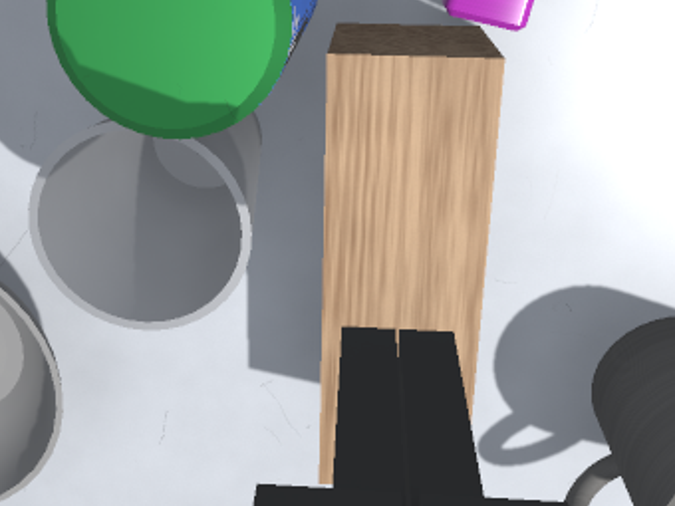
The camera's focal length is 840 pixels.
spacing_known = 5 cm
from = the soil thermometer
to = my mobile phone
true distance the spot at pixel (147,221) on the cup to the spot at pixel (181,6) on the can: 12 cm
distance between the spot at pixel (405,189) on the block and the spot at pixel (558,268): 12 cm
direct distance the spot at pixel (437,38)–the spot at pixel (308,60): 6 cm
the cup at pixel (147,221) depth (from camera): 32 cm
